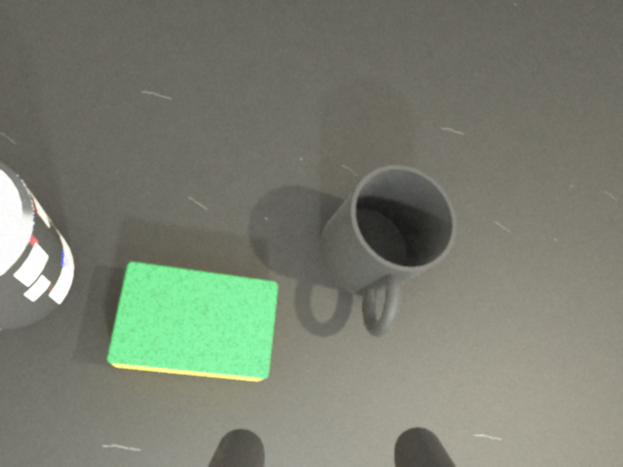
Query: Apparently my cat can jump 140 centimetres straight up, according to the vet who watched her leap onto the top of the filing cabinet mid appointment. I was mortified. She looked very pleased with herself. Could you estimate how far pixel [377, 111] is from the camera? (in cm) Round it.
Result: 45
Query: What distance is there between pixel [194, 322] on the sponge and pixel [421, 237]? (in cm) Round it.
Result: 18
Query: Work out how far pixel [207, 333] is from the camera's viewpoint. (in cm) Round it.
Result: 32
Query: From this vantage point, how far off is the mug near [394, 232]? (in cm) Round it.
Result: 41
